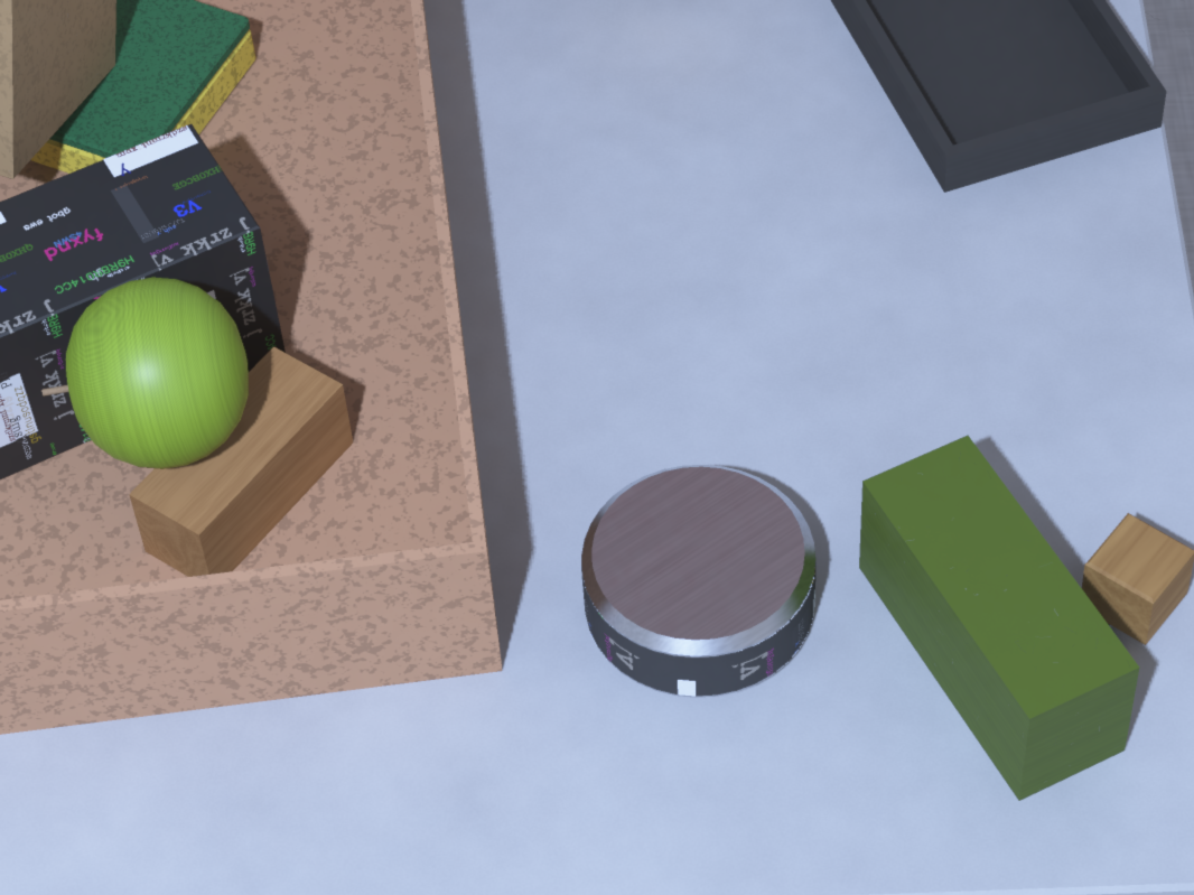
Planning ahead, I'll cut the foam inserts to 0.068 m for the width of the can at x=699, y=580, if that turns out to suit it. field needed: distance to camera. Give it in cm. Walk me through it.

Physical size ~ 8.3 cm
Edge pixels: (582, 581), (814, 581)
Size in pixels = 814 - 582 = 232 px
Focal length ~ 2980 px
Depth = focal length * physical size / size in pixels = 2980 * 8.3 / 232 = 106.6 cm
